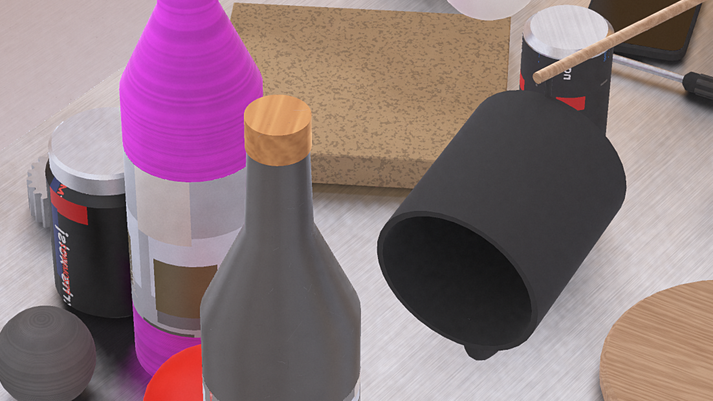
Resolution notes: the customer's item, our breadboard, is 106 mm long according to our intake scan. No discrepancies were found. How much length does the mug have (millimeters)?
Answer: Roughly 119 mm at its longest.
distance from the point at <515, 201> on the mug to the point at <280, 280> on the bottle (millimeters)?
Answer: Just about 121 mm.
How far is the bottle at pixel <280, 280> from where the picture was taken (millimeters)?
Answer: Depth: 1119 mm.
